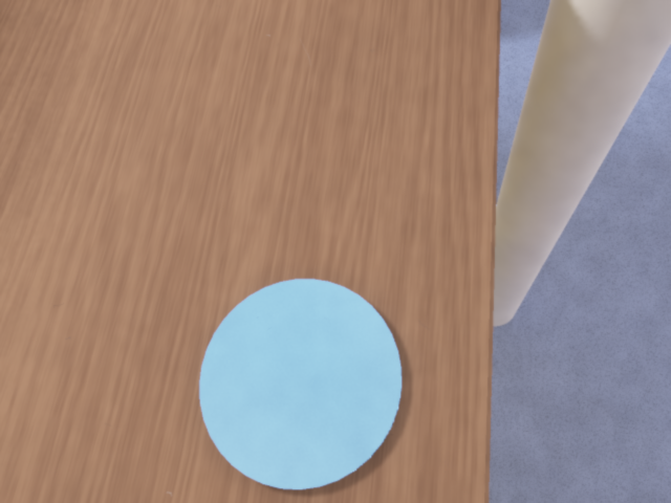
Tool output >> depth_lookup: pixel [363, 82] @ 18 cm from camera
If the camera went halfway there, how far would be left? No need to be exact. 9 cm
